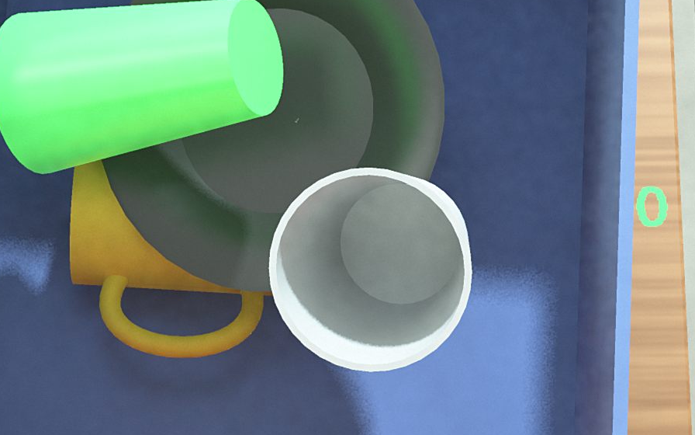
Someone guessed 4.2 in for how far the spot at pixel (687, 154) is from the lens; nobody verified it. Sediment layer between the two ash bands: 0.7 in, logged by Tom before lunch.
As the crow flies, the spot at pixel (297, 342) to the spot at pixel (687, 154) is 37.2 in.
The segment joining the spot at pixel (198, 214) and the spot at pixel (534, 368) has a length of 7.3 in.
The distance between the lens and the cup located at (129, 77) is 46.7 in.
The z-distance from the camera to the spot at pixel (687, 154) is 87.2 in.
